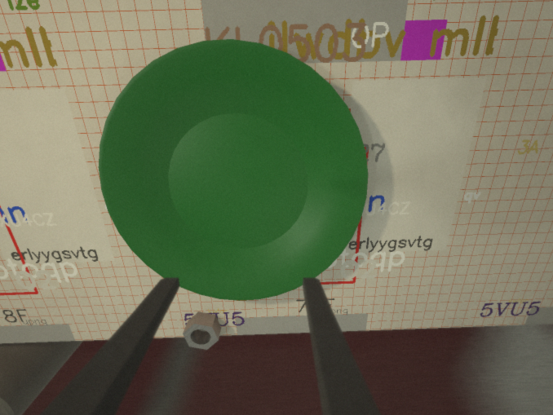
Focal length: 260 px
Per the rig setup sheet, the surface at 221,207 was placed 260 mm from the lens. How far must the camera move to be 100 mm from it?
That comes to 160 mm.
